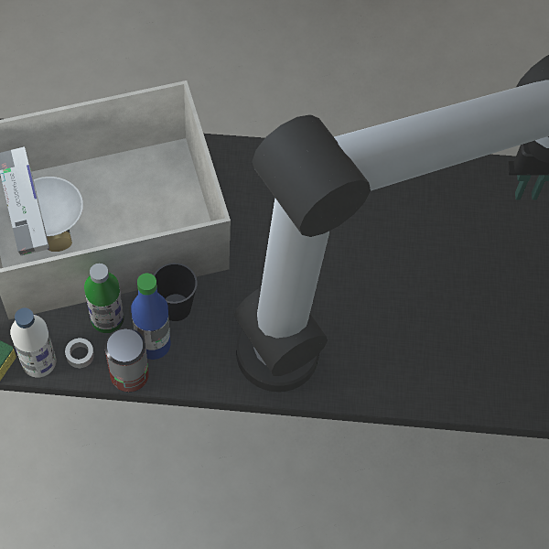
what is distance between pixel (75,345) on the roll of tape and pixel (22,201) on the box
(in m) Measured point to point, pixel (75,345) on the roll of tape and pixel (22,201) on the box are 0.3m apart.
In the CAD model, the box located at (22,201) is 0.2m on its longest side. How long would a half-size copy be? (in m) That would be 0.1m.
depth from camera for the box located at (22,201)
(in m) The box located at (22,201) has a depth from the camera of 2.1m.
